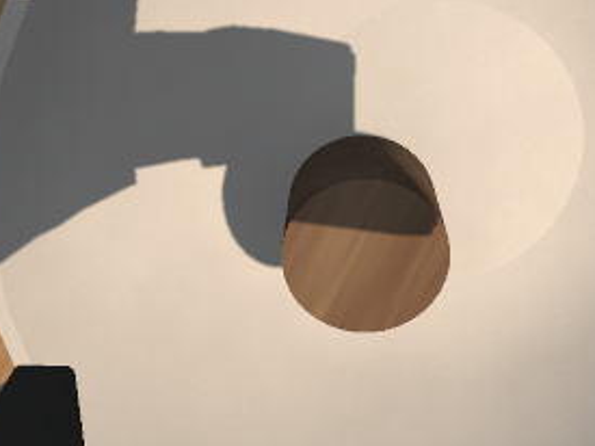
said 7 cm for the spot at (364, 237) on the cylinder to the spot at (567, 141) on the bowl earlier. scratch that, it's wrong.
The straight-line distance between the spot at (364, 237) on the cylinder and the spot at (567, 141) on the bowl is 6 cm.
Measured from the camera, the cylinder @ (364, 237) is 17 cm away.
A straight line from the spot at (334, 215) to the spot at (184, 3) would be 5 cm long.
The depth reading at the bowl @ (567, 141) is 20 cm.
